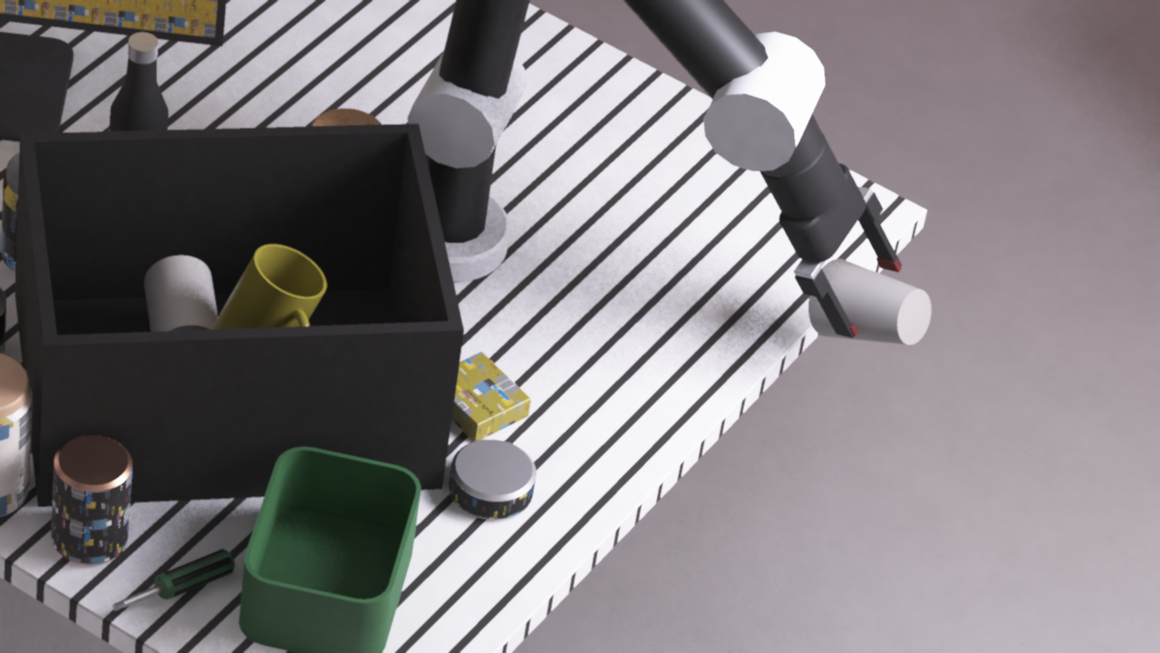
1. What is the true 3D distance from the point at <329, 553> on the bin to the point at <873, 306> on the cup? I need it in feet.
approximately 2 feet
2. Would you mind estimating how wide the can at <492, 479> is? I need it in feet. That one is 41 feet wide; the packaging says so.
About 0.3 feet, going by the photo. Is 41 feet a typo?
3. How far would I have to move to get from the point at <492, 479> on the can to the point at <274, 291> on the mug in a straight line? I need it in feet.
approximately 0.9 feet
